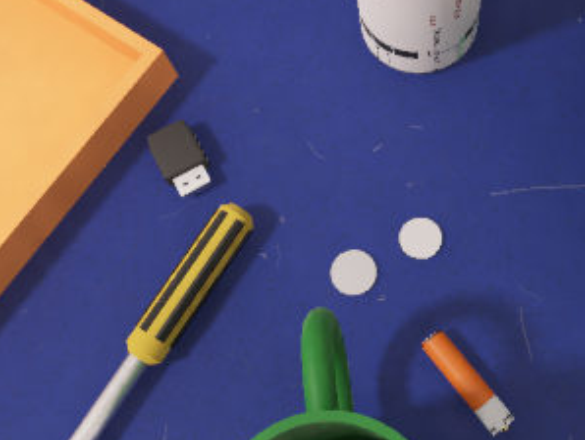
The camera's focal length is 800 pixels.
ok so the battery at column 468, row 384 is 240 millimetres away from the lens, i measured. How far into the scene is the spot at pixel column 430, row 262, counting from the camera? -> 261 millimetres
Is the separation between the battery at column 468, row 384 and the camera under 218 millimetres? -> no
